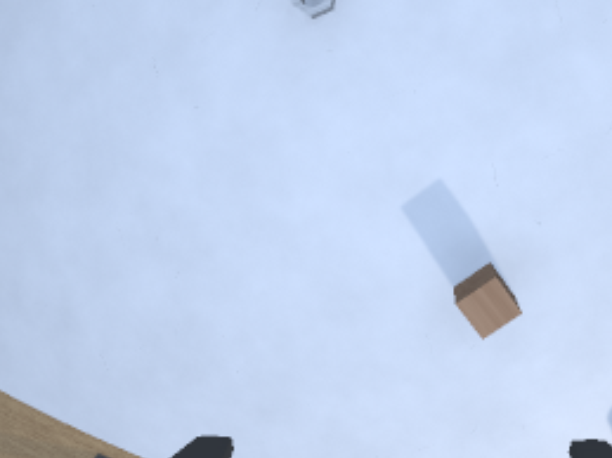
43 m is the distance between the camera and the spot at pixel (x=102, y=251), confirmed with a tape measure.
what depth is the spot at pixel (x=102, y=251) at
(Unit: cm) That 43 m doesn't fit this picture. I'd estimate 42.7 cm.
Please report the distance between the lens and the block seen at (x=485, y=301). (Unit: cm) 33.9 cm
